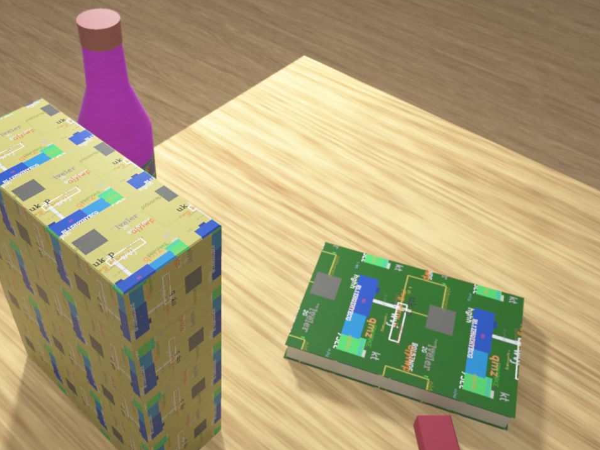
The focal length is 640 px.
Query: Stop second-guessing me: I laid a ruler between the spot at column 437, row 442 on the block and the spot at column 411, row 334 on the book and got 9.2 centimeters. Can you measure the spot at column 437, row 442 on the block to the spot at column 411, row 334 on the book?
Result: 9.2 centimeters.
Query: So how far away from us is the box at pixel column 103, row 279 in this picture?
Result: About 29.3 centimeters.
